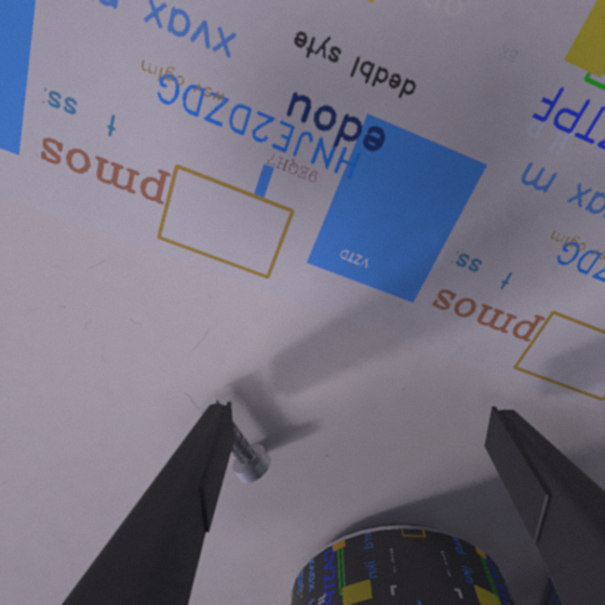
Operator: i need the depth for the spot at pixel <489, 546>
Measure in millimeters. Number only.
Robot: 130
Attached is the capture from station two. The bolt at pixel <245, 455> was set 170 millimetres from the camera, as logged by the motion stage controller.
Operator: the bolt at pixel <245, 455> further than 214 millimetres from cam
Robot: no
